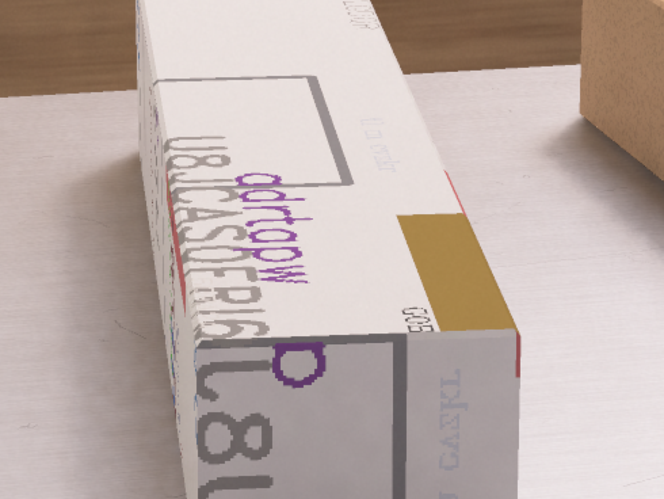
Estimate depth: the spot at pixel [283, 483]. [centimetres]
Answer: 40 centimeters.
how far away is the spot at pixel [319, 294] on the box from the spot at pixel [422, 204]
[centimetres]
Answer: 4 centimeters.
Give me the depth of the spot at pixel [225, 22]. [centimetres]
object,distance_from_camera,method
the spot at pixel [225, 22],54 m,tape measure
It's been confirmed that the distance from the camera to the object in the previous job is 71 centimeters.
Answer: That 54 m doesn't fit this picture. I'd estimate 54 centimeters.
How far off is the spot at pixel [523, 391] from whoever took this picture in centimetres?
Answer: 47 centimeters.
